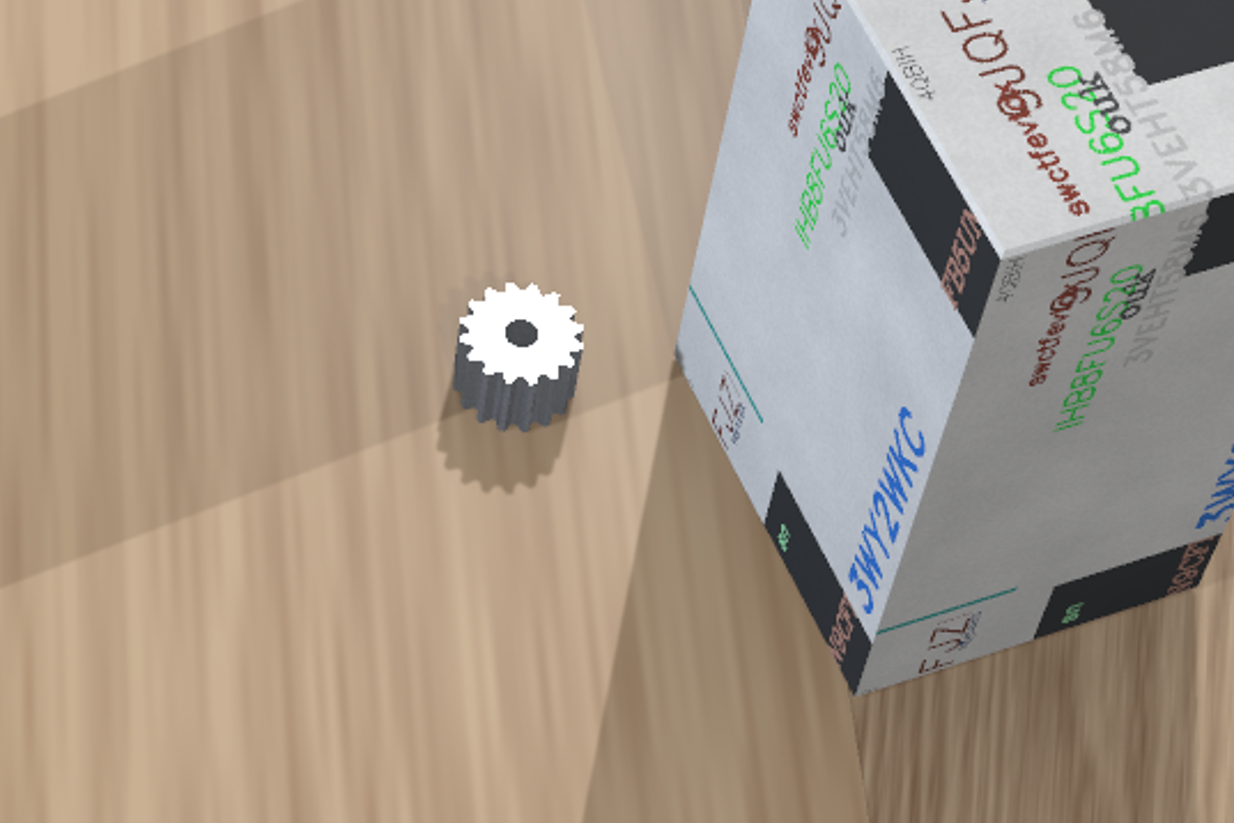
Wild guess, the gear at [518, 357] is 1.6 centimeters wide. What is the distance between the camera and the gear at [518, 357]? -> ~63.9 centimeters
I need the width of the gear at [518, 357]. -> ~2.1 centimeters
